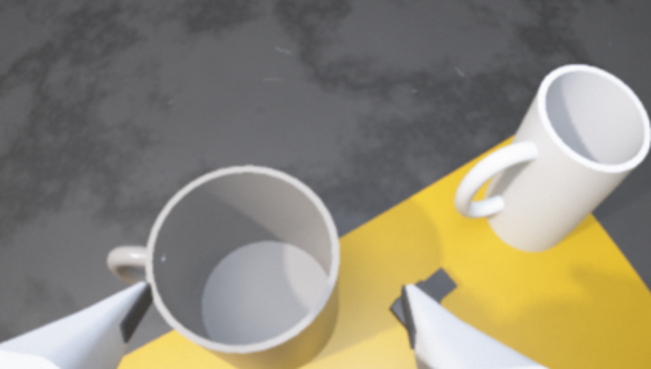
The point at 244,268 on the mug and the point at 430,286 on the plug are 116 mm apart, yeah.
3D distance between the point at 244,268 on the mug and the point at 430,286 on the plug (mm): 116
